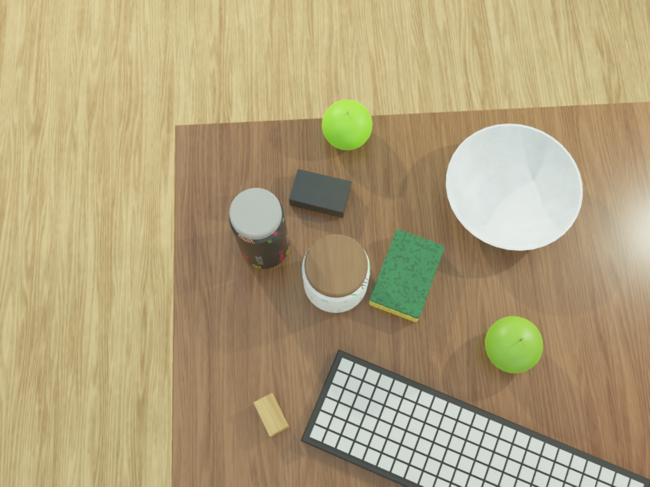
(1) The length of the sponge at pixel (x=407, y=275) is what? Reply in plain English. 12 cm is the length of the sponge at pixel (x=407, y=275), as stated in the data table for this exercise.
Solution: It's 12 cm long.
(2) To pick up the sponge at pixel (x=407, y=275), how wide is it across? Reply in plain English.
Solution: 7.4 cm wide.
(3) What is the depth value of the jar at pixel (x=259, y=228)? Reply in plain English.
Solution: Depth: 93.6 cm.
